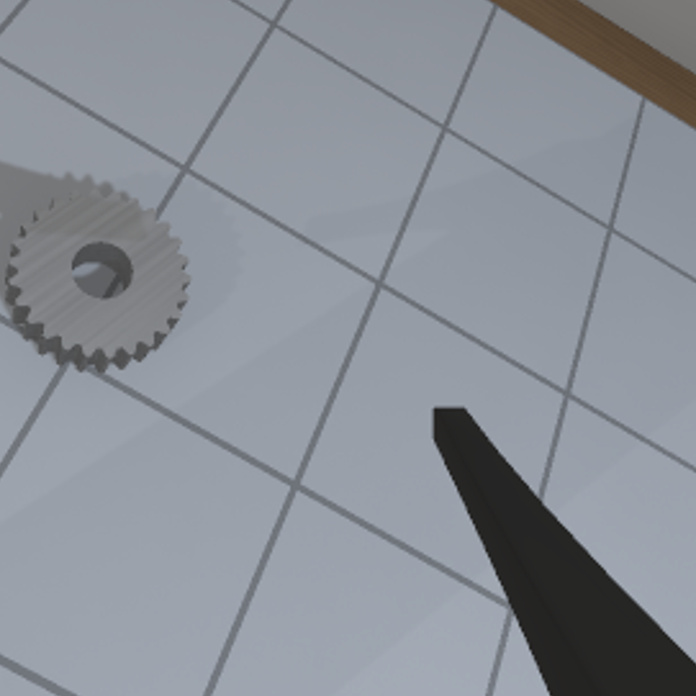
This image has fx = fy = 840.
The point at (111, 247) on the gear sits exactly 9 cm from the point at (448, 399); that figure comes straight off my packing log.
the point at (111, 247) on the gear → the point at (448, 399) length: 9 cm.
